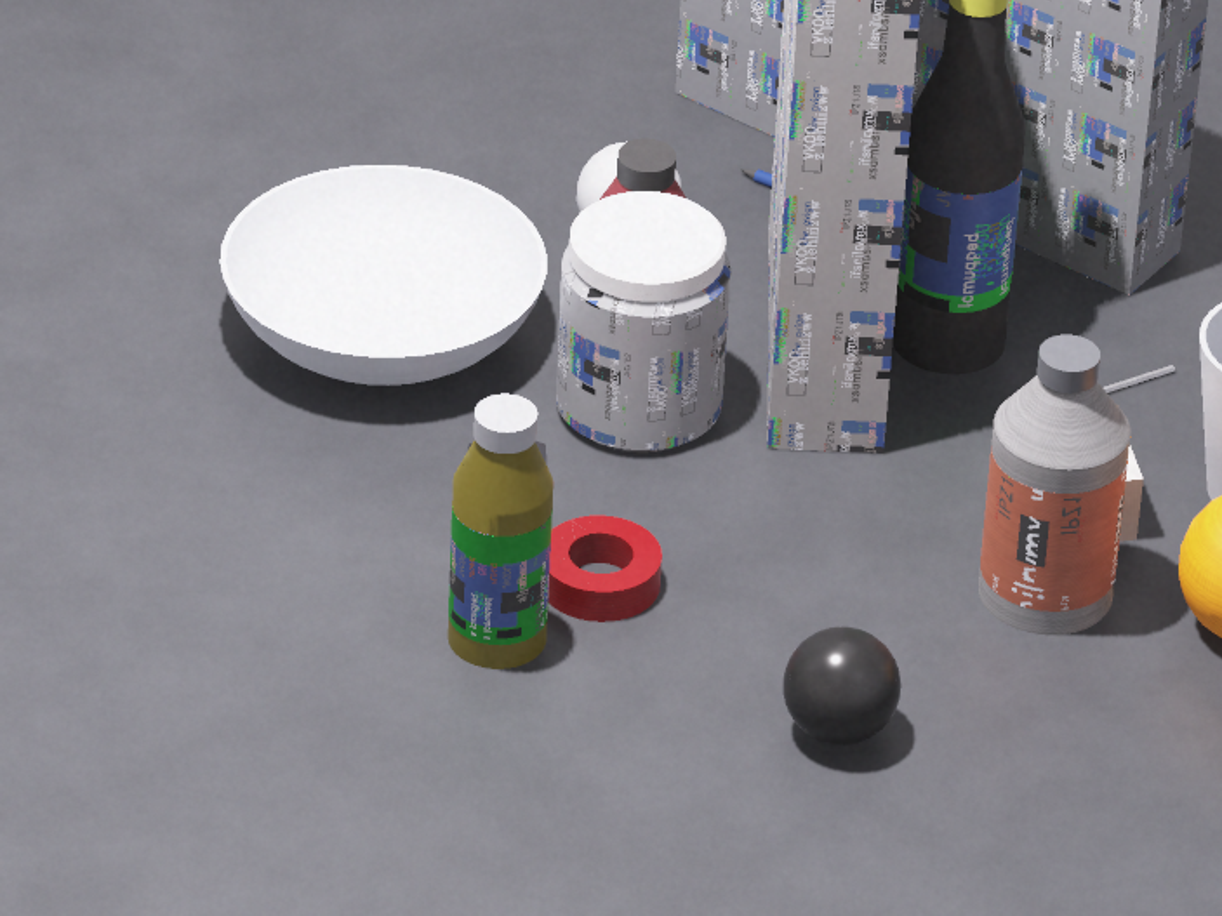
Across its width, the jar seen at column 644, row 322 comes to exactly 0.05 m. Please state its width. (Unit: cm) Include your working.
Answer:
True span = 5.0 cm (given)
Answer: 5.0 cm
